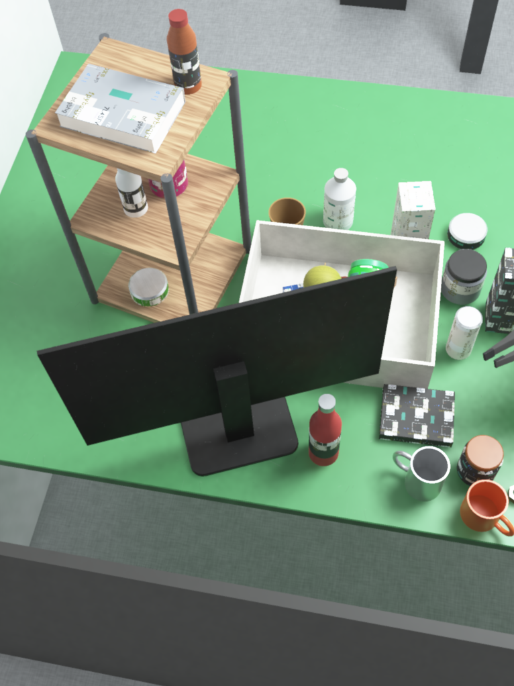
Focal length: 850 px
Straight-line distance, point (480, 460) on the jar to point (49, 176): 0.94 meters.
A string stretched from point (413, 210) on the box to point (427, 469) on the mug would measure 0.52 meters.
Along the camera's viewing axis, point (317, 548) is 2.55 meters out.
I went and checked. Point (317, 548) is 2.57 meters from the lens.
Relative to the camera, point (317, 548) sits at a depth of 2.57 meters.
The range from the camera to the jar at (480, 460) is 1.58 meters.
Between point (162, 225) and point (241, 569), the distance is 1.27 meters.
